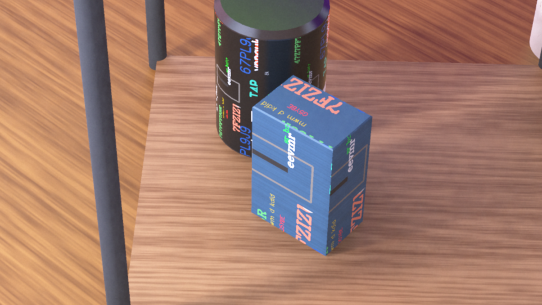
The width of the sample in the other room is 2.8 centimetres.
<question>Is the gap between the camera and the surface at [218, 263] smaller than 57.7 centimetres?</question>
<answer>no</answer>
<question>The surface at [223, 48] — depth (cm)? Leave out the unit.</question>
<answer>81.6</answer>
